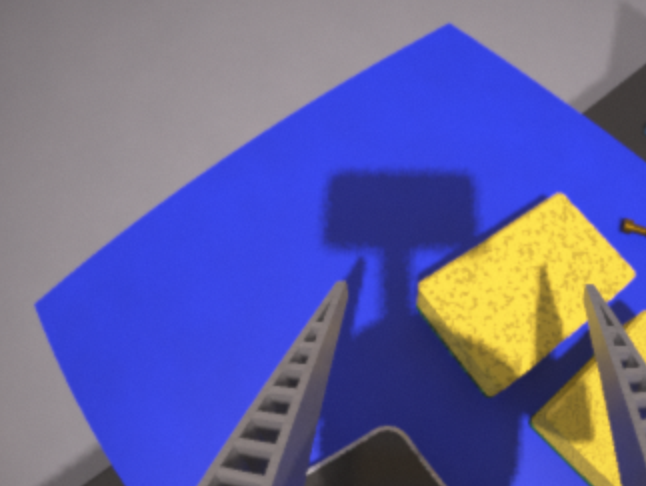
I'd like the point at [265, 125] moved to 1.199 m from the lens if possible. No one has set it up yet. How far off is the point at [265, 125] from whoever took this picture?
1.447 m
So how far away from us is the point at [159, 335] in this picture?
0.236 m
